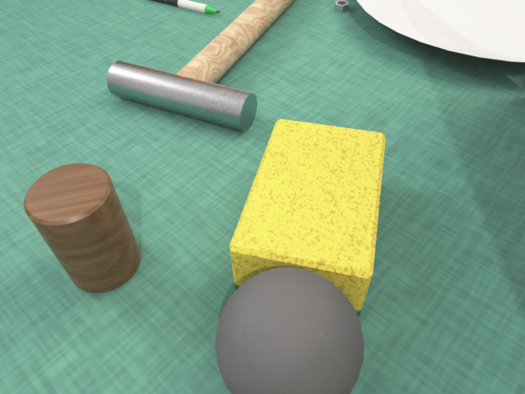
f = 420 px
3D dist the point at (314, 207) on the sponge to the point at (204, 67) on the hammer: 6.5 inches.
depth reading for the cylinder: 6.9 inches.
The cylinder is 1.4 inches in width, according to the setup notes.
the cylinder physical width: 1.4 inches.
